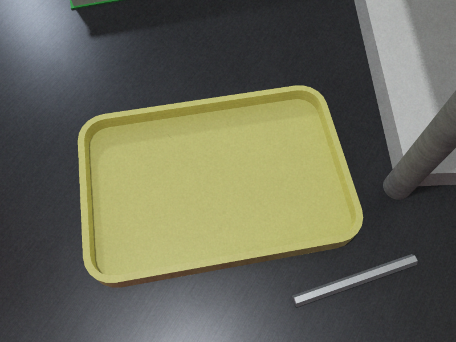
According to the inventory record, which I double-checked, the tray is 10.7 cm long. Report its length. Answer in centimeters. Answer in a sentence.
The true length of the tray, not its pixel size, is 10.7 cm.
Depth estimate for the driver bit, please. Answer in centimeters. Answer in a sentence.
The distance from the camera to the driver bit is 16.5 cm.
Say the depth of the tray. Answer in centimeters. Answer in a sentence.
In camera coordinates, the tray has a depth of 18.3 cm.
